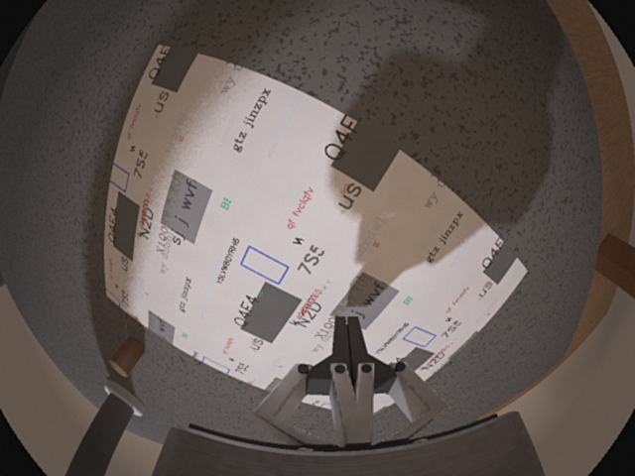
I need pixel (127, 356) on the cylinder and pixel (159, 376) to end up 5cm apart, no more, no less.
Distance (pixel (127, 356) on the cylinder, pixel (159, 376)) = 7cm
